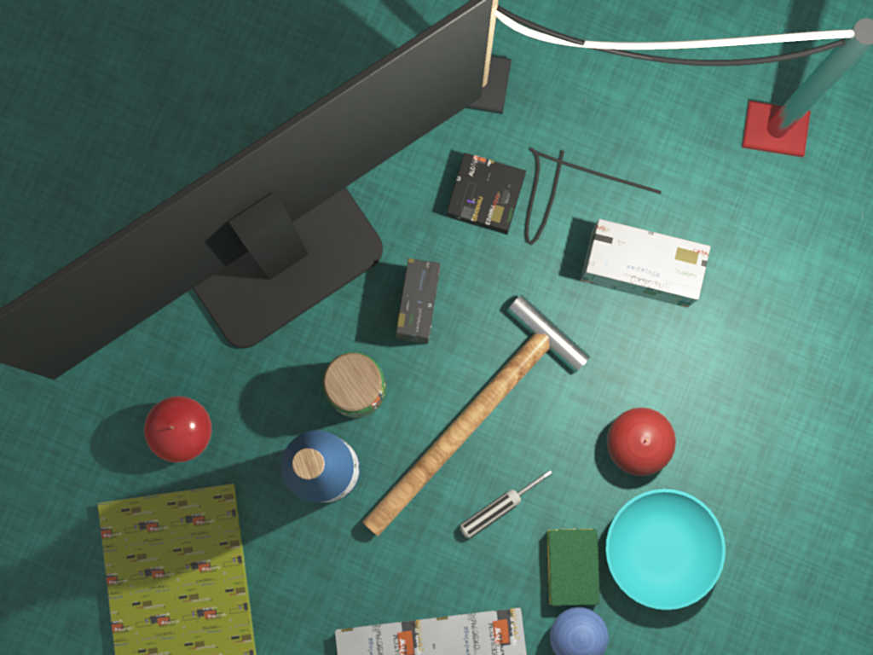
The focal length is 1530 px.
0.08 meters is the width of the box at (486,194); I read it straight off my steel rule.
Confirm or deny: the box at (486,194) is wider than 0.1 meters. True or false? false
